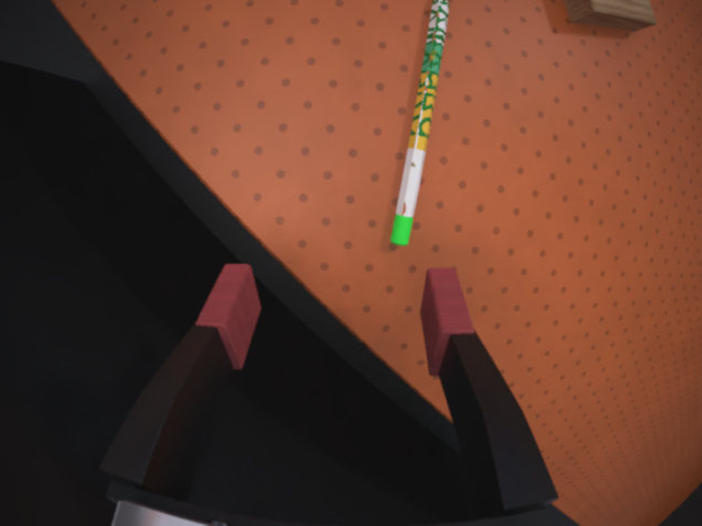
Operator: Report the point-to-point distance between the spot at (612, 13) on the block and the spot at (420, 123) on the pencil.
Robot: ~14.4 cm
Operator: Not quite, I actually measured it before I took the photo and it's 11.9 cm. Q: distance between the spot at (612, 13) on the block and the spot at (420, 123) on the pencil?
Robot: 11.9 cm
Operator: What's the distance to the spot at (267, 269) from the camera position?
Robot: ~65.8 cm
